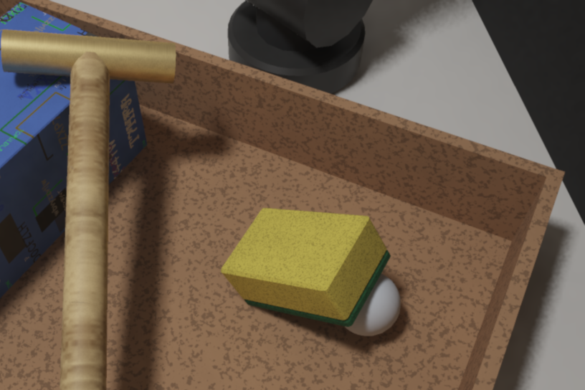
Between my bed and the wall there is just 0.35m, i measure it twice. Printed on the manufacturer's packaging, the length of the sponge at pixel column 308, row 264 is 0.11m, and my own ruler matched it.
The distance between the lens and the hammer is 0.45m.
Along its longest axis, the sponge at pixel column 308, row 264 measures 0.11m.
